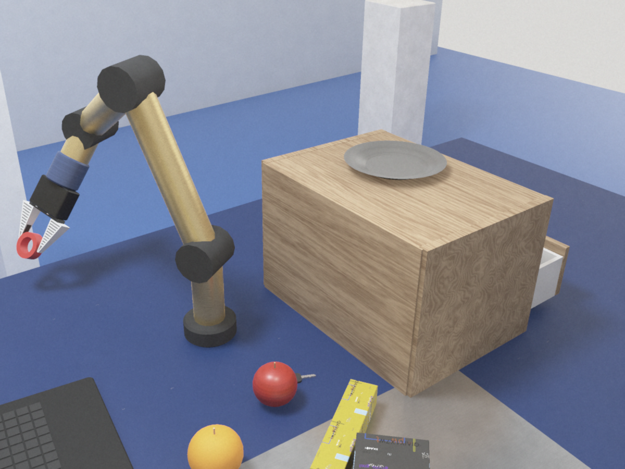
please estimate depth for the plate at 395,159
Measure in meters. Looks like 1.247m.
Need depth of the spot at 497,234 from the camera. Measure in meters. I'd say 1.051m.
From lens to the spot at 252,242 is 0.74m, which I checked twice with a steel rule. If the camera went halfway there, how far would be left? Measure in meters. It works out to 0.37m.
